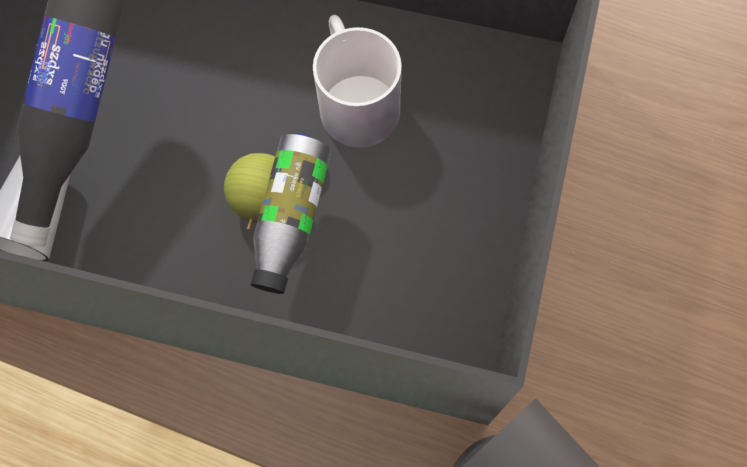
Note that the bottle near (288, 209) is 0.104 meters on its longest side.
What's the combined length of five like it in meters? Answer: 0.52 meters.
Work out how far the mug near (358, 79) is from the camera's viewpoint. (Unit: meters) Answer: 0.677 meters.
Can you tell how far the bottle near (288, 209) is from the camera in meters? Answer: 0.569 meters.
